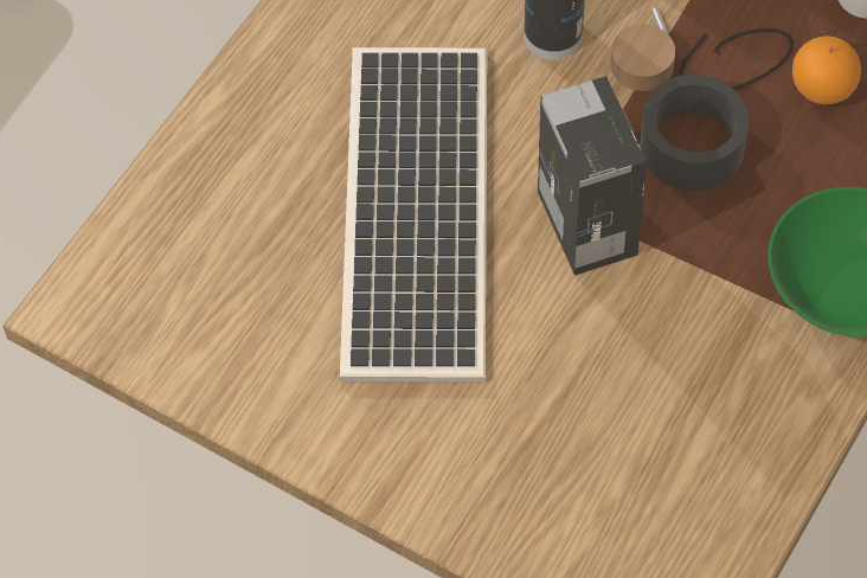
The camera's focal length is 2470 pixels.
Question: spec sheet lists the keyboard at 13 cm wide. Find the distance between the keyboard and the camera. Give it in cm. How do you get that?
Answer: Real size = 13.0 cm (as stated)
Opposite edges: (346, 214), (486, 215)
Size in the image = sqrt((486 - 346)^2 + (215 - 214)^2) = 140 px
Depth = focal length * real size / size in the image = 2470 * 13.0 / 140 = 229.4 cm
